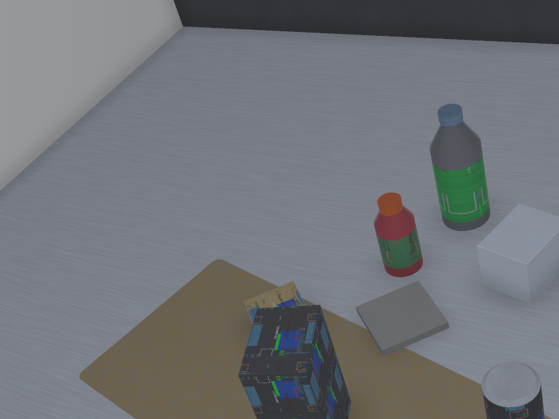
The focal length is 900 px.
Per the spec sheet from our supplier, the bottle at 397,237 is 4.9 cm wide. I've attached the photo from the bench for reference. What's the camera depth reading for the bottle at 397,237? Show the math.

Real size: about 4.9 cm (your figure)
Endpoints: (377, 239), (416, 230)
Apparent size = sqrt((416 - 377)^2 + (239 - 230)^2) = 40 px
Distance from the camera = focal length * real size / apparent size = 900 * 4.9 / 40 = 110.2 cm
